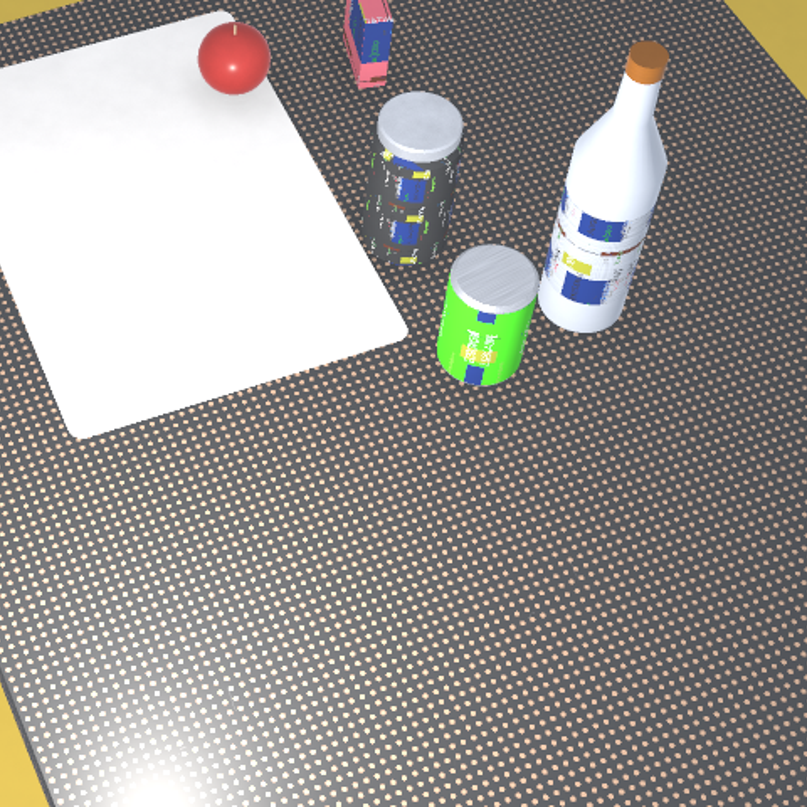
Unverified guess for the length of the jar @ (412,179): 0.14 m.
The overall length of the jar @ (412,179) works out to 0.16 m.
